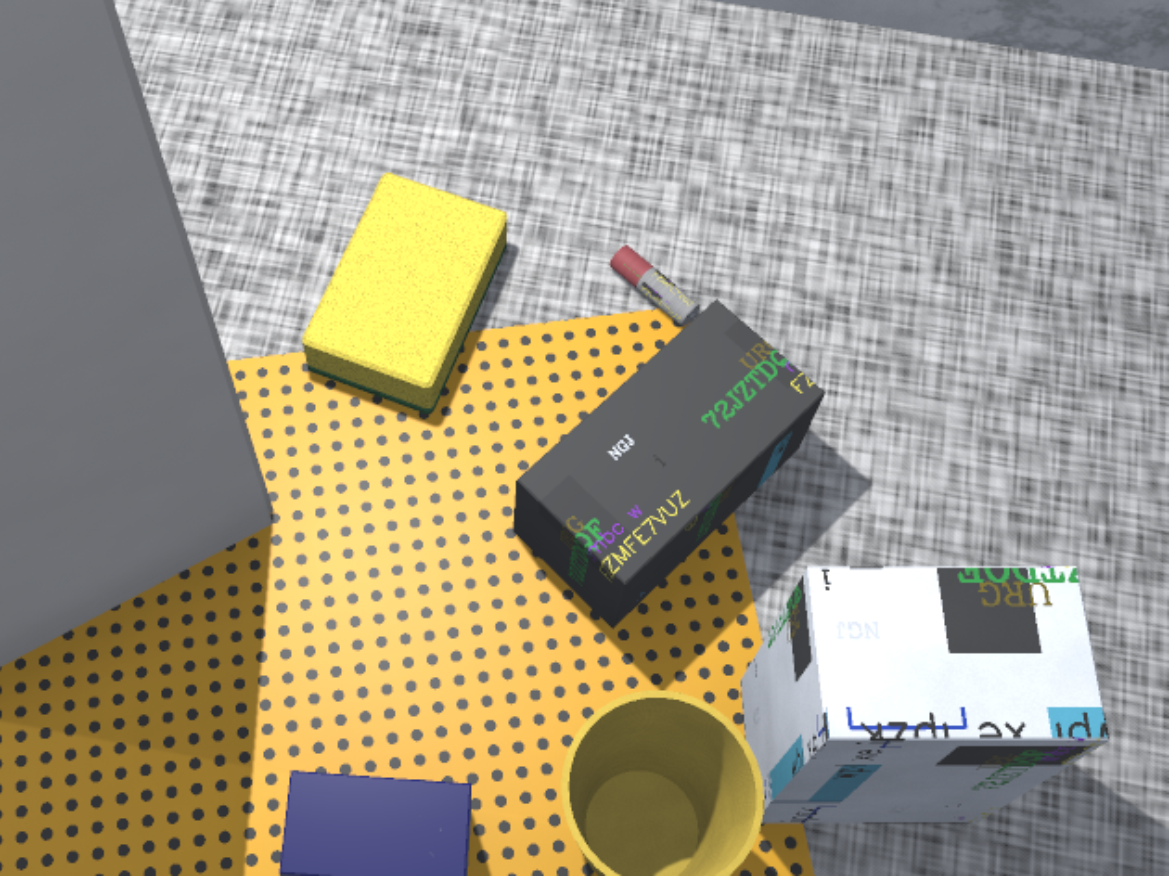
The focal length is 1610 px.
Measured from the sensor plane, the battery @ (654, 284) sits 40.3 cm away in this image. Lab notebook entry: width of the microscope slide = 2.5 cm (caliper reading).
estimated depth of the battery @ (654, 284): 40.3 cm
